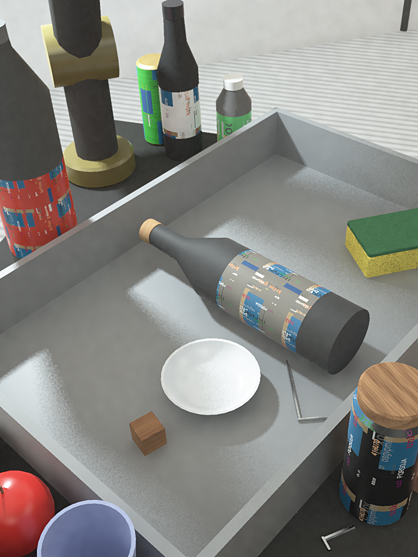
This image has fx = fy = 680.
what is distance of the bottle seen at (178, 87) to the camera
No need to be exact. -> 98cm
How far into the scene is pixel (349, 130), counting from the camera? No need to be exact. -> 273cm
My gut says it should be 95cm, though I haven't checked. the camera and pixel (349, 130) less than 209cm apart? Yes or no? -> No
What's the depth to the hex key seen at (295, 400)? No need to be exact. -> 69cm
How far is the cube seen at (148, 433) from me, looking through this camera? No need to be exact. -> 64cm
